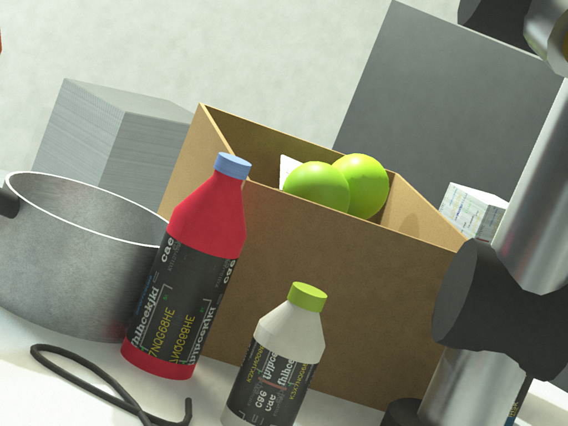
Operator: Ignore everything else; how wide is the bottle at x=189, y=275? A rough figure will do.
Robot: 7cm
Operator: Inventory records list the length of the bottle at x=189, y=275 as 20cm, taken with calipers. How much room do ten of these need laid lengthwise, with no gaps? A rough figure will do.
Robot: 200cm
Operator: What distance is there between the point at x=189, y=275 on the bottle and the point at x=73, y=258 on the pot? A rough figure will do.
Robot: 10cm
